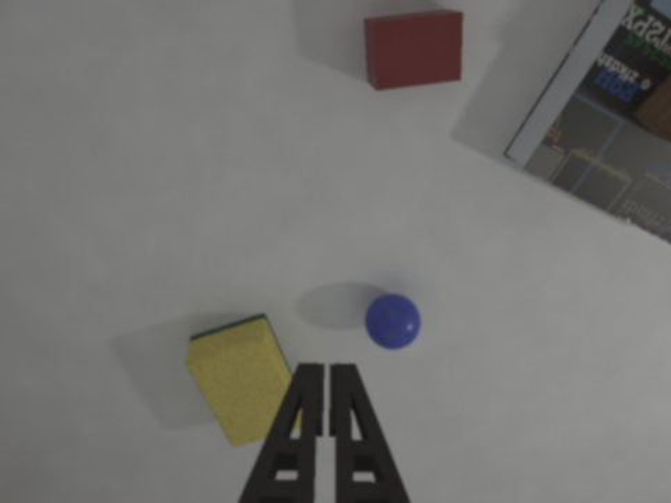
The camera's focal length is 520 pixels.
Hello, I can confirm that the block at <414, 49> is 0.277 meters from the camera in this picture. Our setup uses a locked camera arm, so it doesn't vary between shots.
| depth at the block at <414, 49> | 0.277 meters |
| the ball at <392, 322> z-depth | 0.347 meters |
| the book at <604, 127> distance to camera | 0.309 meters |
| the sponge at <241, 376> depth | 0.357 meters |
